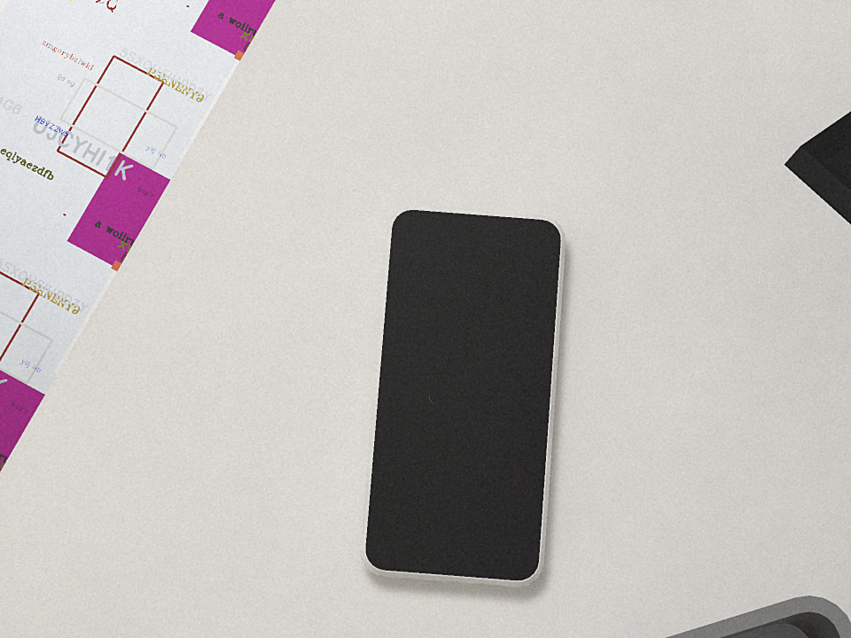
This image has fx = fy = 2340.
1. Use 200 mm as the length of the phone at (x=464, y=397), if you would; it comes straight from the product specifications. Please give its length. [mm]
200 mm
